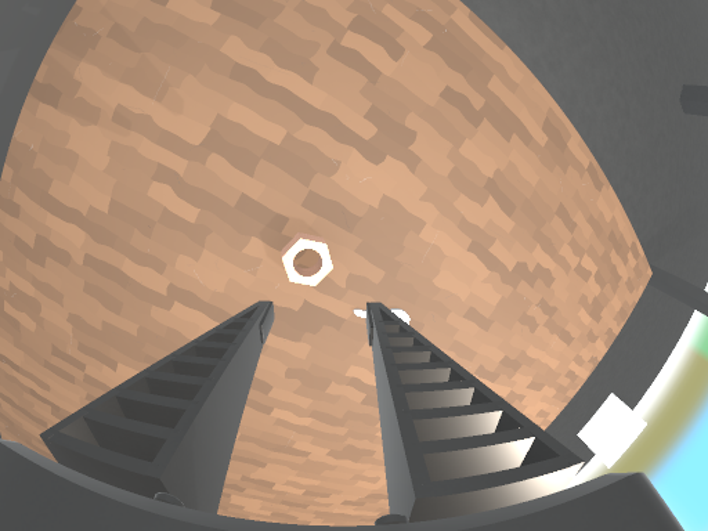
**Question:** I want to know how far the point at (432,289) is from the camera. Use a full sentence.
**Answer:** Seen from the camera, the point at (432,289) lies at a depth of 27.7 centimeters.

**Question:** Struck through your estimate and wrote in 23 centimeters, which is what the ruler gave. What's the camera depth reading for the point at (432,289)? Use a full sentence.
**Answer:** The camera is separated from the point at (432,289) by 23 centimeters.

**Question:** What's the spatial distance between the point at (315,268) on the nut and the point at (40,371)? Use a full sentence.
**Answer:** The vector from the point at (315,268) on the nut to the point at (40,371) has a length of 26 centimeters.

